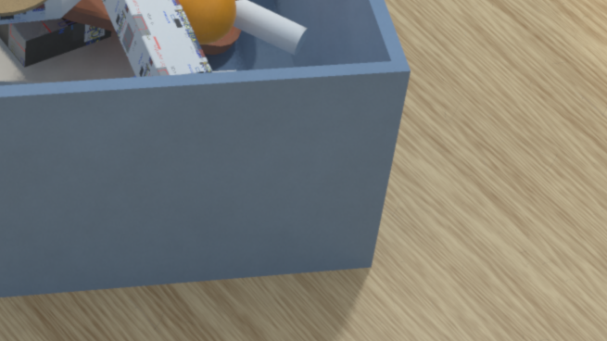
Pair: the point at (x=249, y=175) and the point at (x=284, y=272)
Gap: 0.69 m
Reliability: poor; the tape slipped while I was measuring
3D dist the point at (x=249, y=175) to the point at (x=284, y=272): 0.12 m
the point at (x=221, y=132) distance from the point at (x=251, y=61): 0.32 m
